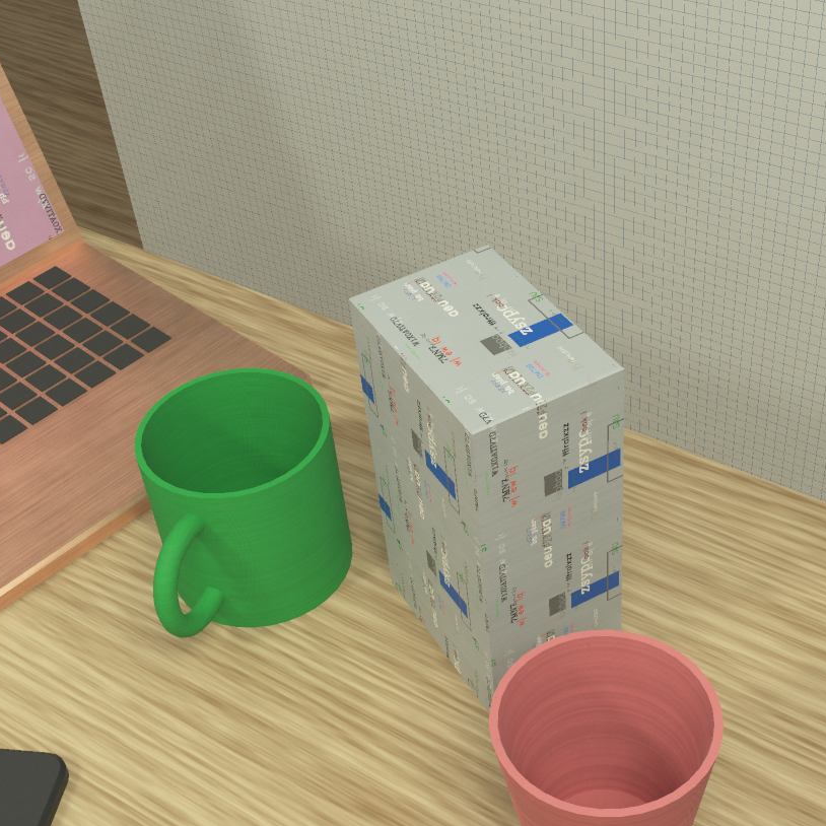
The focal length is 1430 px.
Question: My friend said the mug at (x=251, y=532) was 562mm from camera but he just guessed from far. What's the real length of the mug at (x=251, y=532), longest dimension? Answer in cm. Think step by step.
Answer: Depth ≈ 64.1 cm
Endpoints: (224, 371), (260, 626)
Apparent span = √((260 - 224)² + (626 - 371)²) = 258 px
Actual span = depth × apparent span / focal length = 64.1 × 258 / 1430 = 11.6 cm
